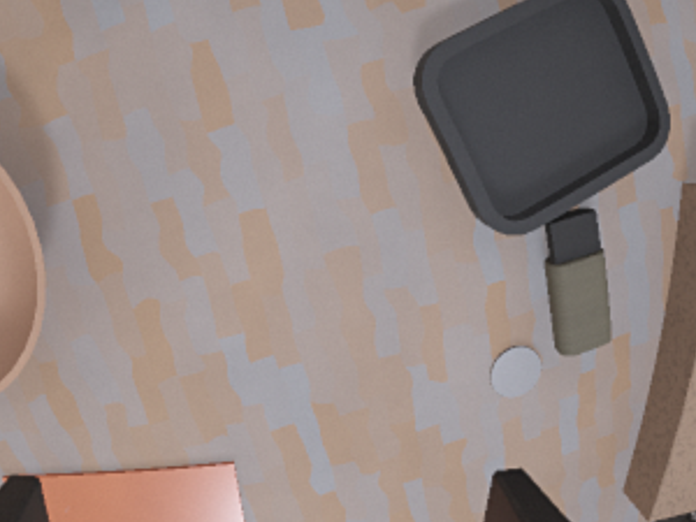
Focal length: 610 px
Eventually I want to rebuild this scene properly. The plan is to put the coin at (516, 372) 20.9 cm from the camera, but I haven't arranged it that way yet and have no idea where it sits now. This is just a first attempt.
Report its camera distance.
25.7 cm

